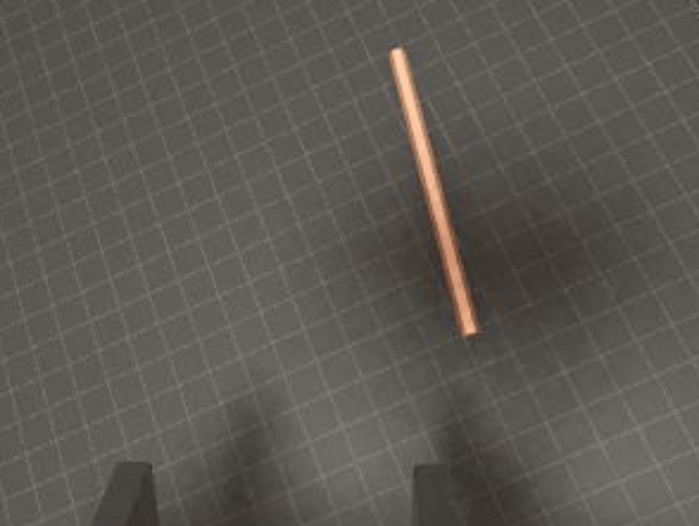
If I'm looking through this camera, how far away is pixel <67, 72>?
around 232 mm
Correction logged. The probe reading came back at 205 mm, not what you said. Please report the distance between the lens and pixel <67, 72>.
205 mm
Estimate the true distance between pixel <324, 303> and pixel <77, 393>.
around 62 mm
